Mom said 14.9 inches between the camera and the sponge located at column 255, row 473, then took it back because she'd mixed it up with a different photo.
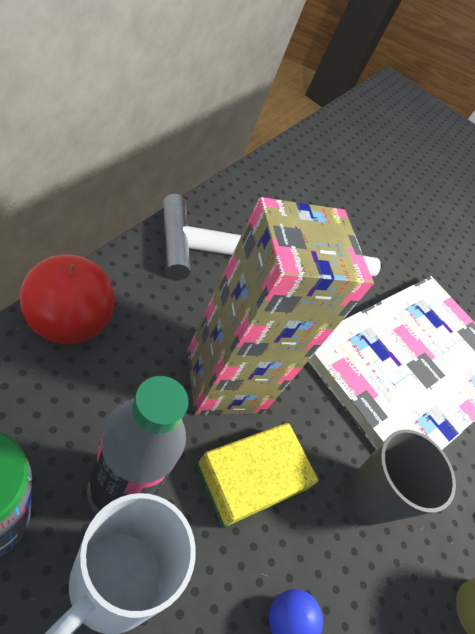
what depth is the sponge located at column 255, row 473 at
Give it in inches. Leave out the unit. 16.7
